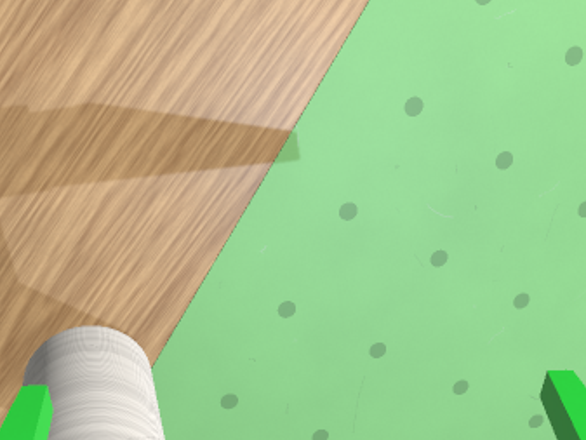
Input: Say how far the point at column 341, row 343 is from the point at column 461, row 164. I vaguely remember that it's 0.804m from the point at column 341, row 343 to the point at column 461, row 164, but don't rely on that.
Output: 0.062m
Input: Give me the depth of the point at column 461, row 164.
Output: 0.219m
